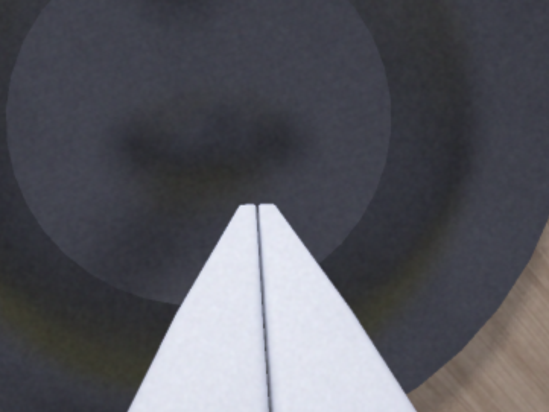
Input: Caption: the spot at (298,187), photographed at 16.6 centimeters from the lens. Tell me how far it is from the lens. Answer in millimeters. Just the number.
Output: 166
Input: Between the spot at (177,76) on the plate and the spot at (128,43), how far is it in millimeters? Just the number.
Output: 16
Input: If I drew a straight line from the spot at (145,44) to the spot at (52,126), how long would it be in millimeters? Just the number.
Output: 34
